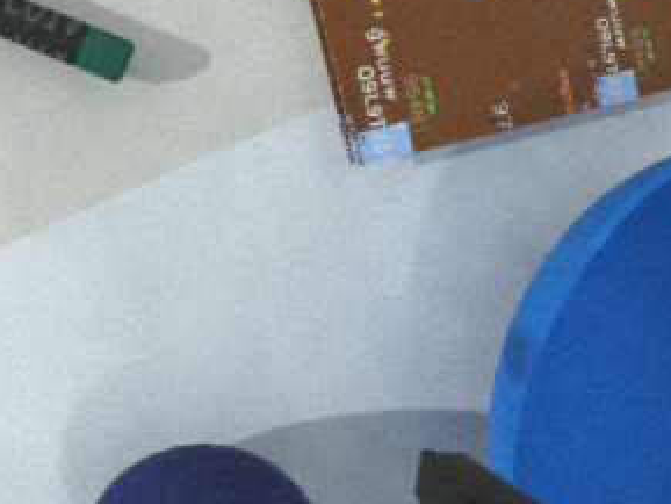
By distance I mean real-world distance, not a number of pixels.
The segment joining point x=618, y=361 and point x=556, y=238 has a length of 50 millimeters.
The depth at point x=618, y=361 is 235 millimeters.
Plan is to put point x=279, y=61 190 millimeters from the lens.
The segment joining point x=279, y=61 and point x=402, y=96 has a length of 35 millimeters.
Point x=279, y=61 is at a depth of 195 millimeters.
